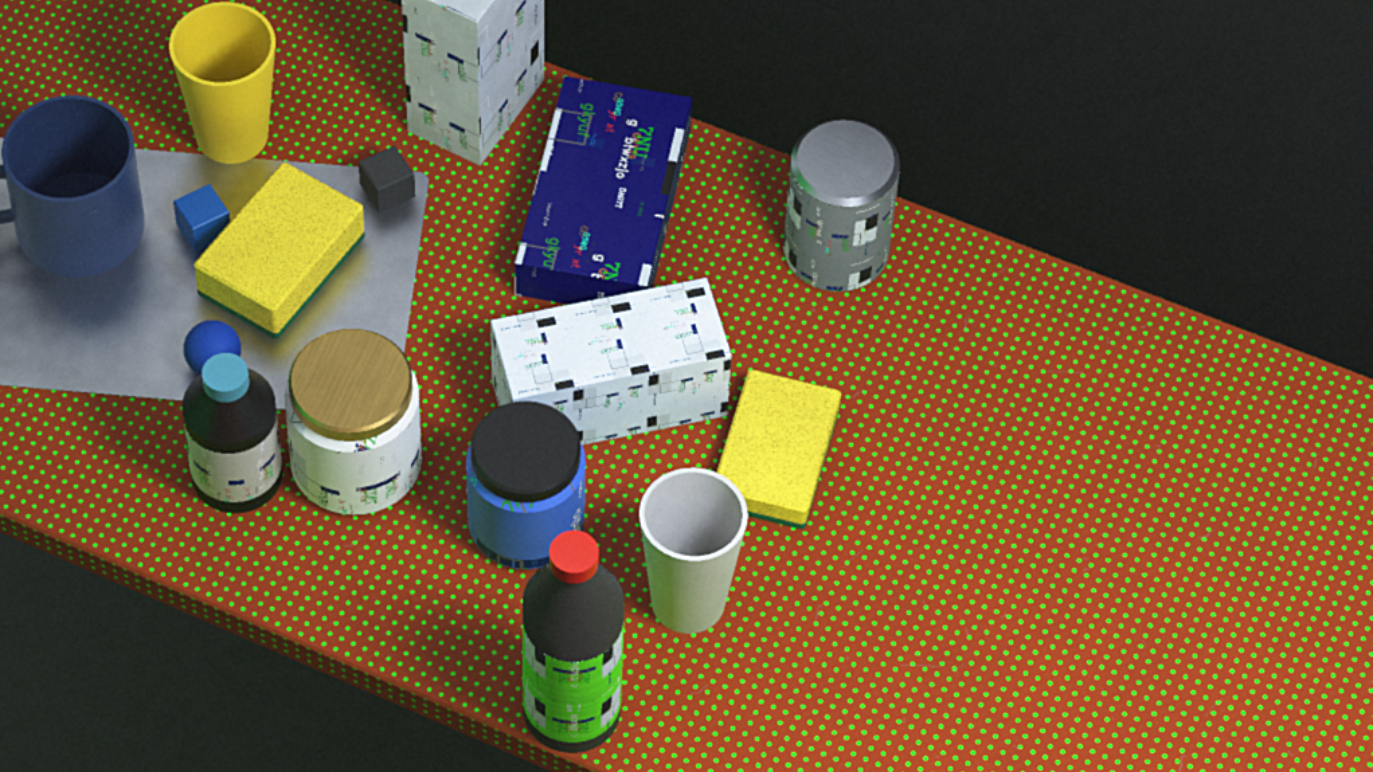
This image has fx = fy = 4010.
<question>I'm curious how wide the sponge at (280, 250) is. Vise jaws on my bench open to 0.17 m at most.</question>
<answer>0.08 m</answer>
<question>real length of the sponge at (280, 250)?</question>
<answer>0.11 m</answer>
